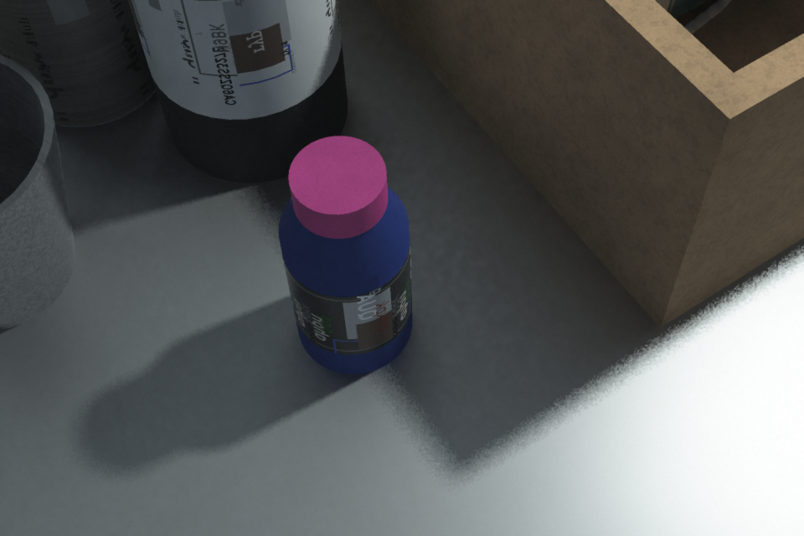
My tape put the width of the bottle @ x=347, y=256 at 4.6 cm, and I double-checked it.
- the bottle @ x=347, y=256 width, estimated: 4.6 cm
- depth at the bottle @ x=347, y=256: 40.6 cm
